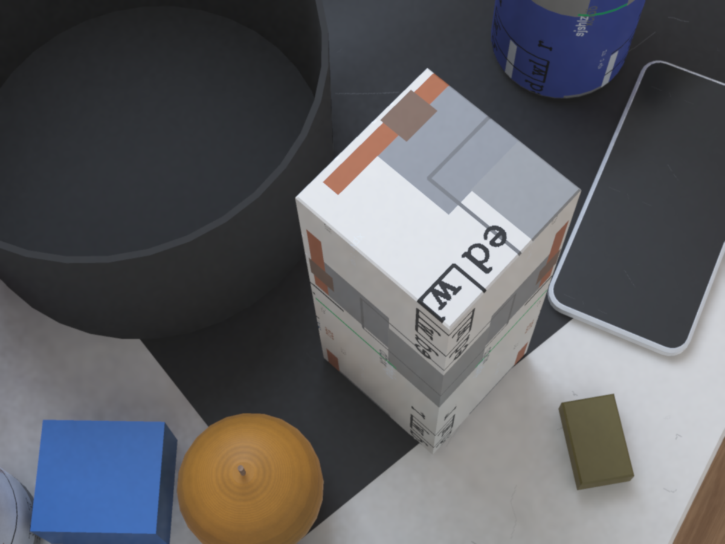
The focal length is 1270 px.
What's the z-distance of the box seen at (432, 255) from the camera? 17.1 inches from the camera.
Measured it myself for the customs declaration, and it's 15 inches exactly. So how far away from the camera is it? Depth: 15 inches.
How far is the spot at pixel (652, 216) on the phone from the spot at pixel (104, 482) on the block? Straight line: 10.3 inches.
